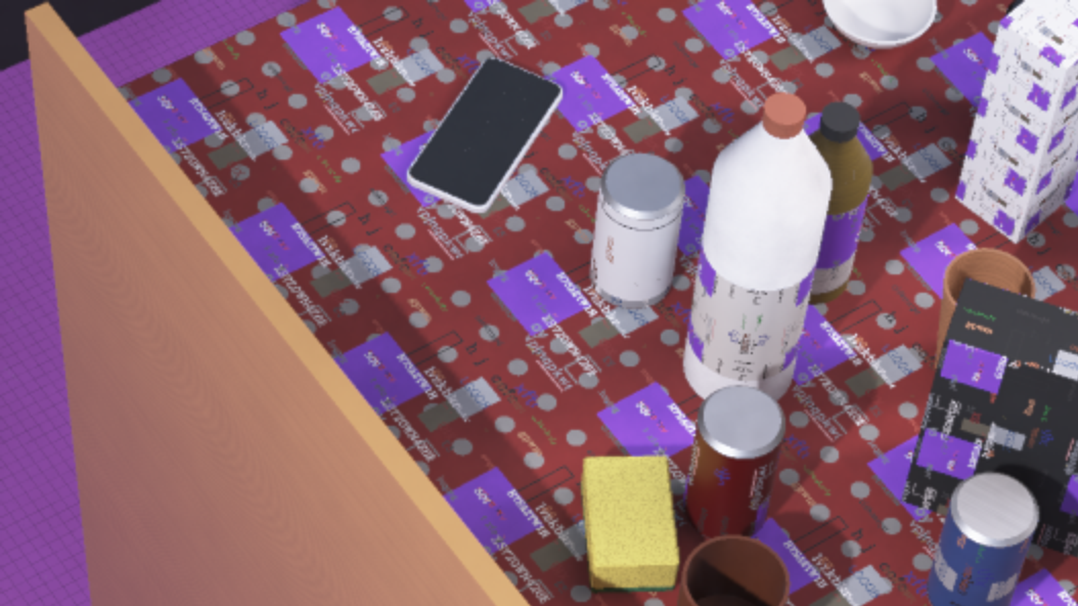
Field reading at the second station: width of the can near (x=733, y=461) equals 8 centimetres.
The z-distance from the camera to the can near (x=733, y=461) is 301 centimetres.
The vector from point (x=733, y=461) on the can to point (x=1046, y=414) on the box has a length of 29 centimetres.
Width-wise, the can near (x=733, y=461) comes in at 8 centimetres.
